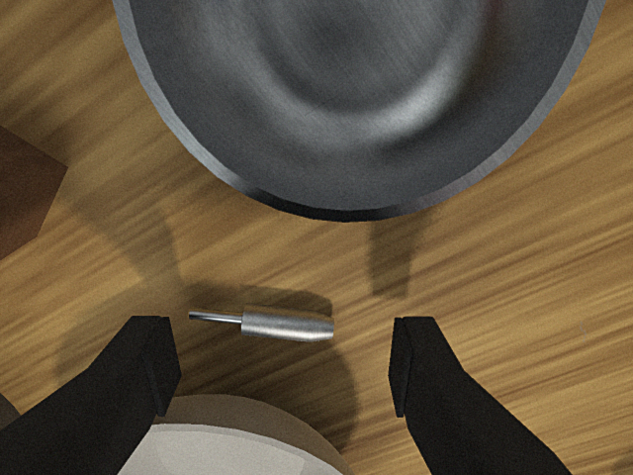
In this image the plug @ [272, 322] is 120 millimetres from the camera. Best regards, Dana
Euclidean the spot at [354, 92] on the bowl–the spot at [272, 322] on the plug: 71 millimetres
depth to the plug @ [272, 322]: 120 millimetres
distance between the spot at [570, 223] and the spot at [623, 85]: 38 millimetres
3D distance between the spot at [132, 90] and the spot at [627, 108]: 127 millimetres
